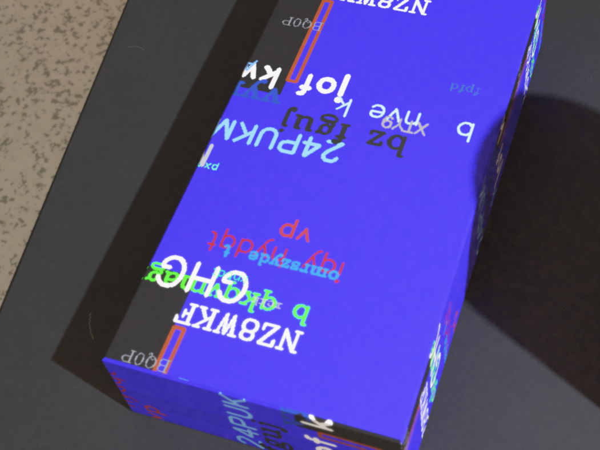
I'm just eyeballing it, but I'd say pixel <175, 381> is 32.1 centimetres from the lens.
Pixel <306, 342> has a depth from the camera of 29.3 centimetres.
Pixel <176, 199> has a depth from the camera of 37.2 centimetres.
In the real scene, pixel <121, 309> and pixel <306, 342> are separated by 8.3 centimetres, point to point.
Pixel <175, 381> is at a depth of 29.2 centimetres.
